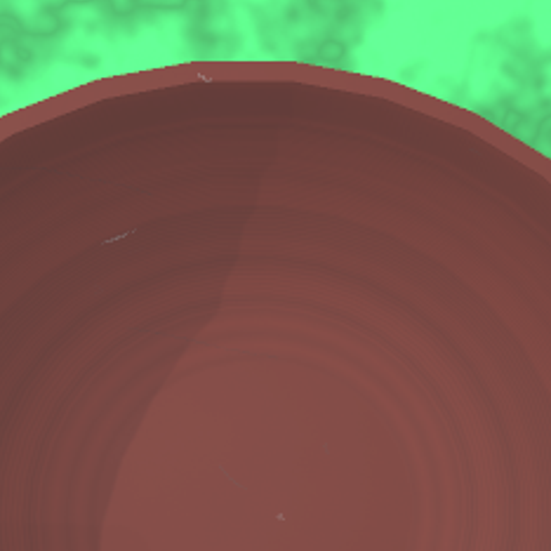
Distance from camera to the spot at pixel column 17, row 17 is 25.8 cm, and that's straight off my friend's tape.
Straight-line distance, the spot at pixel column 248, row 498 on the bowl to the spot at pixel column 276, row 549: 1.9 cm.
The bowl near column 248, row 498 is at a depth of 25.4 cm.
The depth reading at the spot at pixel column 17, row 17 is 25.8 cm.
